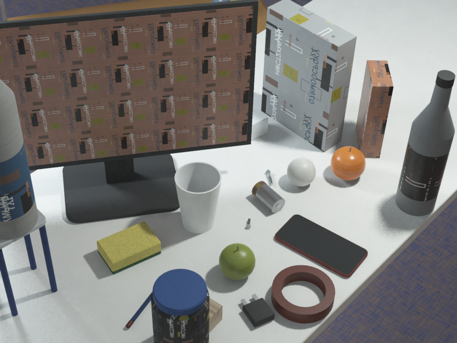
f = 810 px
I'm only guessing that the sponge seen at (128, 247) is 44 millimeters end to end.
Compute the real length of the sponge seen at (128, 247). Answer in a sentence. The longest visible dimension of the sponge seen at (128, 247) is 102 millimeters.
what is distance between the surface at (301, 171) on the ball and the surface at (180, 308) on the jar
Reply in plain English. Straight-line distance, the surface at (301, 171) on the ball to the surface at (180, 308) on the jar: 469 millimeters.
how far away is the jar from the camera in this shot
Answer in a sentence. The camera sees the jar at a depth of 1185 millimeters.
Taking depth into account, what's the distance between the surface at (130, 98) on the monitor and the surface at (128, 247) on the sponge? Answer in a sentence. From the surface at (130, 98) on the monitor to the surface at (128, 247) on the sponge it is 264 millimeters.
